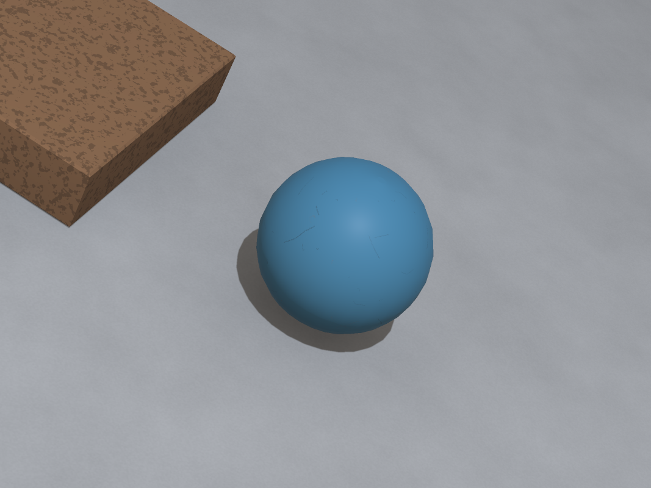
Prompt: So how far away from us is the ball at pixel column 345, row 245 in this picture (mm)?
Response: 493

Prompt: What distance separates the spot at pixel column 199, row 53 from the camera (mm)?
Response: 582

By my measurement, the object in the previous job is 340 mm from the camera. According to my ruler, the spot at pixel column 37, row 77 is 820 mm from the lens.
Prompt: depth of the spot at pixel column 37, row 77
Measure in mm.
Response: 820

